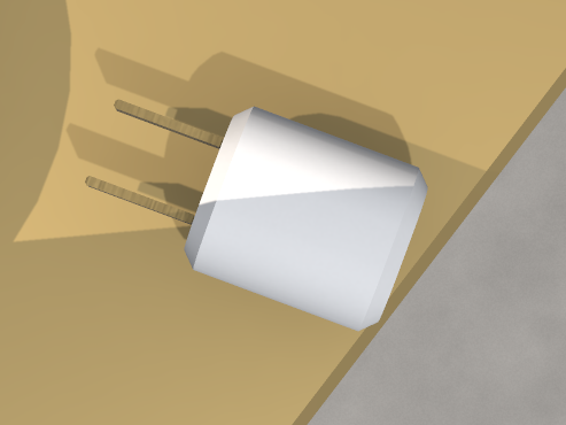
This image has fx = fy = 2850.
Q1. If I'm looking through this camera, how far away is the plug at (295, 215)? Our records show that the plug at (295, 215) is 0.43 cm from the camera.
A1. I think there's been a mix-up: it looks like 0.434 metres, not 0.43 cm.

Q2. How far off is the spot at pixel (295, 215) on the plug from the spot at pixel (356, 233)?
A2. 0.01 metres

